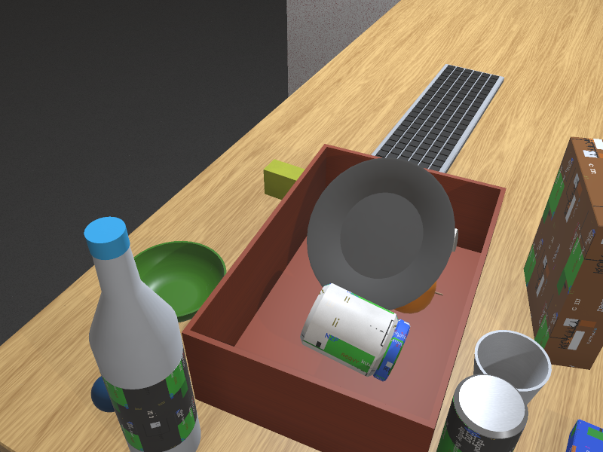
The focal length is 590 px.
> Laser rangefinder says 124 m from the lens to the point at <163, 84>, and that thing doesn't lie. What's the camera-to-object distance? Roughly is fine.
It looks closer to 124 inches, so I'd double-check that 124 m.
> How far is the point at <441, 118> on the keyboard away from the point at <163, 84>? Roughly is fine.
92 inches
